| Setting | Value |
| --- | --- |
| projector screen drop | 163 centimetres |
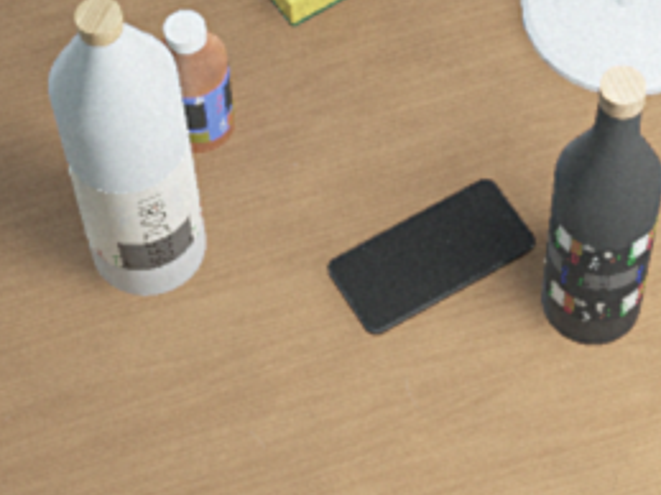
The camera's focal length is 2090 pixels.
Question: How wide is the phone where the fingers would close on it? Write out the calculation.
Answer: Distance: about 159.9 cm
Opposite edges: (411, 217), (454, 295)
Apparent span = sqrt((454 - 411)^2 + (295 - 217)^2) = 89 px
True span = distance * apparent span / focal length = 159.9 * 89 / 2090 = 6.8 cm
